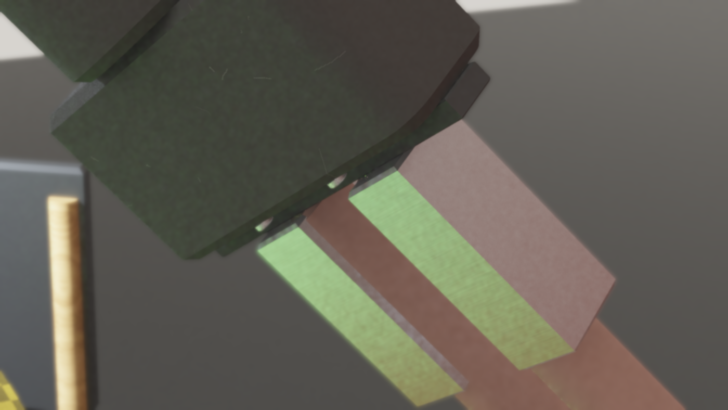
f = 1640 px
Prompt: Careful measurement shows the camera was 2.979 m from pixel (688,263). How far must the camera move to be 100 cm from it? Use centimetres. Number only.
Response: 197.9

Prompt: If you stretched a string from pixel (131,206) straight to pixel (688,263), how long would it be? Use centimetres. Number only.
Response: 271.2

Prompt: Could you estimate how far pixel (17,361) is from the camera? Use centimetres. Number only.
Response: 135.4

